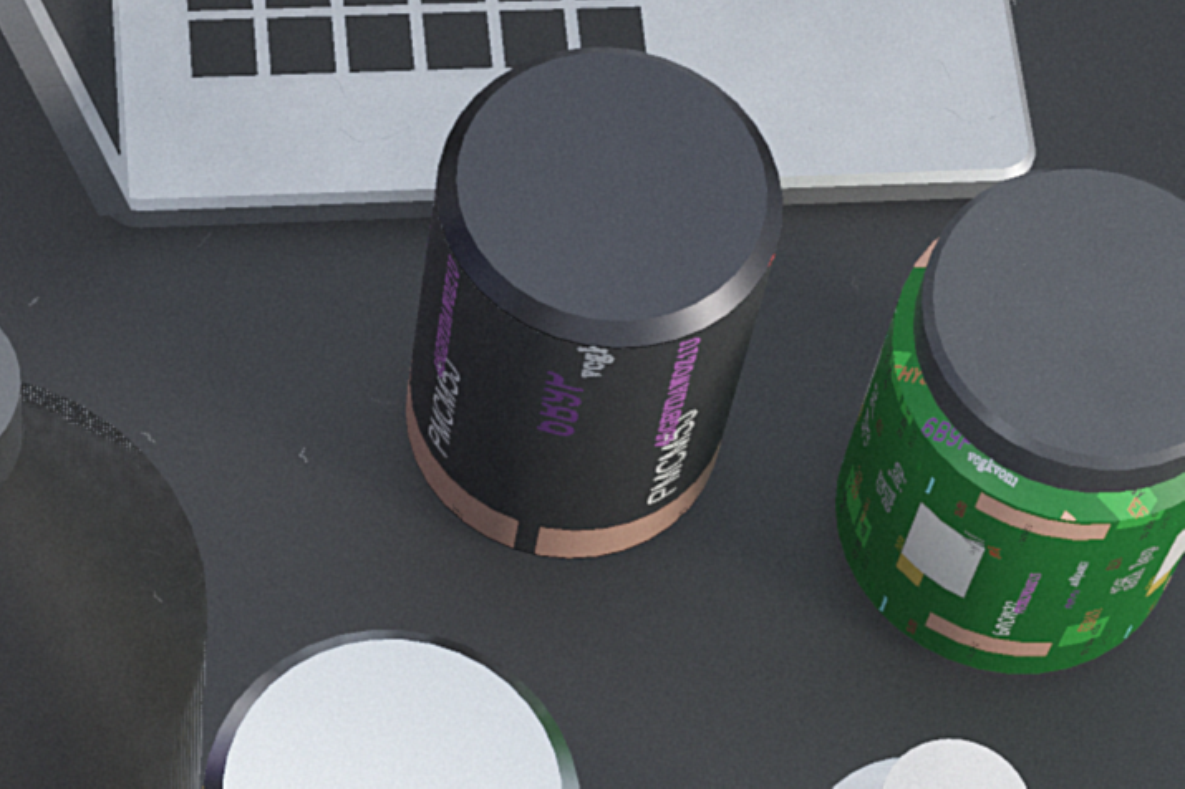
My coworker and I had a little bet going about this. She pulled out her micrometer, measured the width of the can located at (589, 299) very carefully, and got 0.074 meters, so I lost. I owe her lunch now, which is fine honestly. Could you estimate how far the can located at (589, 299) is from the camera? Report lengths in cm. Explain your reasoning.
True size ≈ 7.4 cm (given)
Opposite edges: (425, 262), (749, 343)
Size in the image = sqrt((749 - 425)^2 + (343 - 262)^2) = 334 px
Focal length ≈ 4040 px
Depth = focal length * true size / size in the image = 4040 * 7.4 / 334 = 89.5 cm
